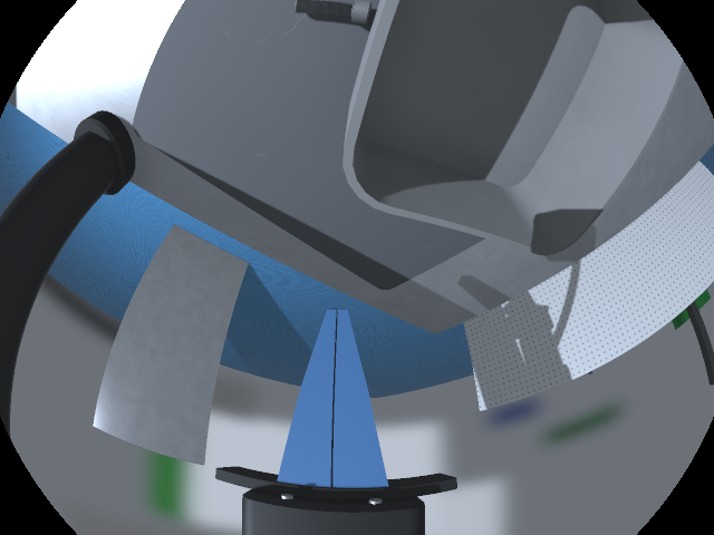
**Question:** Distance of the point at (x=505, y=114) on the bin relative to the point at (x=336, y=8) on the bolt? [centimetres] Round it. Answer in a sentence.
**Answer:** A string stretched from the point at (x=336, y=8) on the bolt to the point at (x=505, y=114) on the bin would measure 13 centimetres.

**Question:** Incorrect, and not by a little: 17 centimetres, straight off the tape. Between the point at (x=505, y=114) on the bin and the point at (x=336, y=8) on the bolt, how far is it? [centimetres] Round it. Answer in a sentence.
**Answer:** The segment joining the point at (x=336, y=8) on the bolt and the point at (x=505, y=114) on the bin has a length of 17 centimetres.

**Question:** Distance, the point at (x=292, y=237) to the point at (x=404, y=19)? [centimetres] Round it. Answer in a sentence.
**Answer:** The 3D distance between the point at (x=292, y=237) and the point at (x=404, y=19) comes to 27 centimetres.

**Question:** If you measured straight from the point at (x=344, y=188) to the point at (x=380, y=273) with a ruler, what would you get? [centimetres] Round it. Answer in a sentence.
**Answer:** The Euclidean distance from the point at (x=344, y=188) to the point at (x=380, y=273) measures 15 centimetres.

